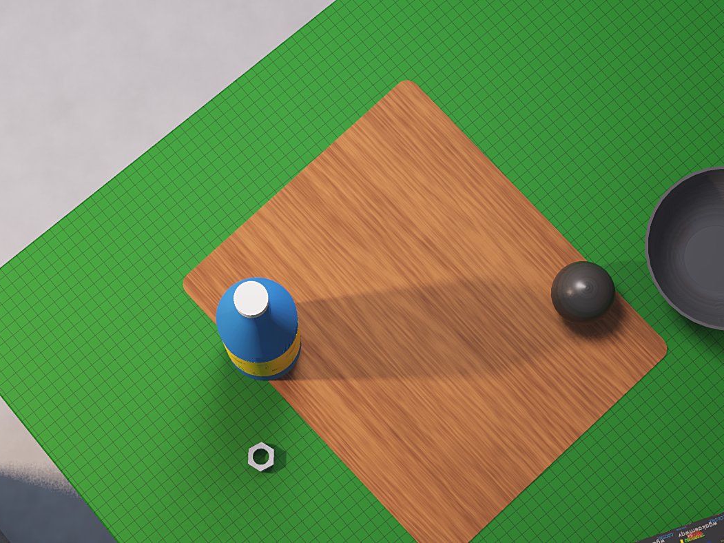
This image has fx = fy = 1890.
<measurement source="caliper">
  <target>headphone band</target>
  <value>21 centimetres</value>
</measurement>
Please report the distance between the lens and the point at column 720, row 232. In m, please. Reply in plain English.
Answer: Looks like 1.97 metres.
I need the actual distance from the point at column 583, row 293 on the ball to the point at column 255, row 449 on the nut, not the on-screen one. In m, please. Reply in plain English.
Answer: About 0.37 metres.
